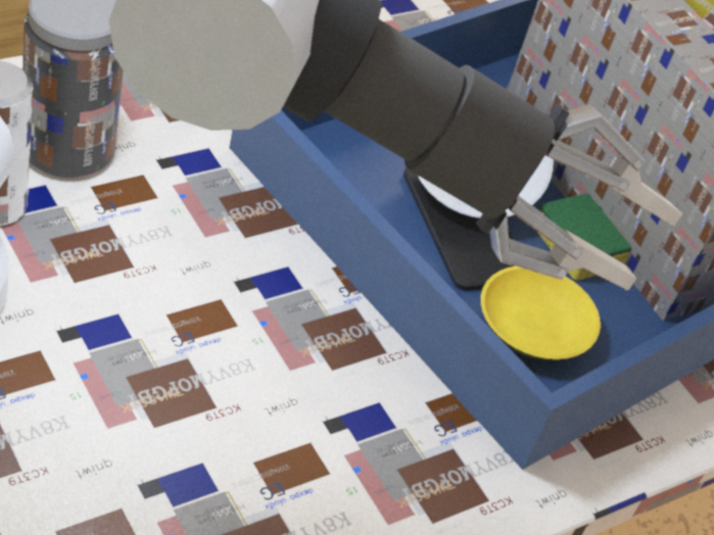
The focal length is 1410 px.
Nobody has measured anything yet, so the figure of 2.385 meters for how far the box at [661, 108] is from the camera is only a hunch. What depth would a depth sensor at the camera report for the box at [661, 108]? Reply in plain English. Close to 1.154 meters.
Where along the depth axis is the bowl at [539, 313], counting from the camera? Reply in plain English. Approximately 1.184 meters.
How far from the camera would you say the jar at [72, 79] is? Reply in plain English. Roughly 1.109 meters.
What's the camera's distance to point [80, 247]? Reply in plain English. About 1.141 meters from the camera.
